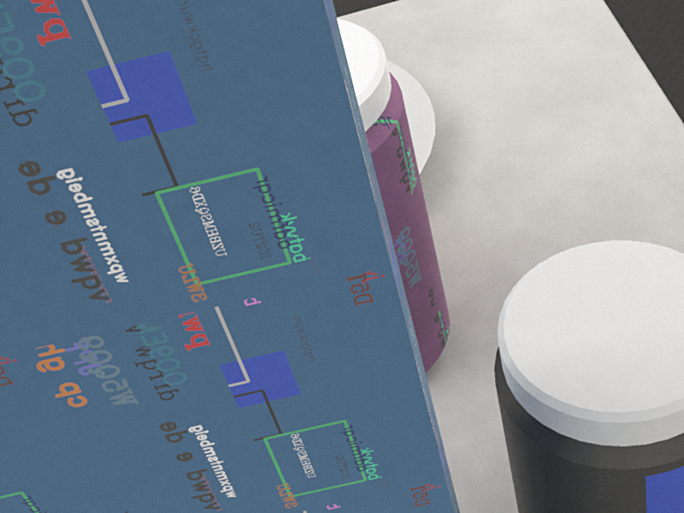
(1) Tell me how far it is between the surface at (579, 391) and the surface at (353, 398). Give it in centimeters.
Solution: 9.7 cm
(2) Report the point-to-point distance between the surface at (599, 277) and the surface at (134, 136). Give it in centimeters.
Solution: 19.1 cm
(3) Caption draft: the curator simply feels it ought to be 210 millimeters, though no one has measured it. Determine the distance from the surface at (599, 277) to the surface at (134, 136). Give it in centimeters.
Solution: 19.1 cm
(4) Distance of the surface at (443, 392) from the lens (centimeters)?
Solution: 46.4 cm
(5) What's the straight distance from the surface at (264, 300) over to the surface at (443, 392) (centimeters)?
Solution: 26.4 cm
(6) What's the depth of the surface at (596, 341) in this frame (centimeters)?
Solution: 31.8 cm
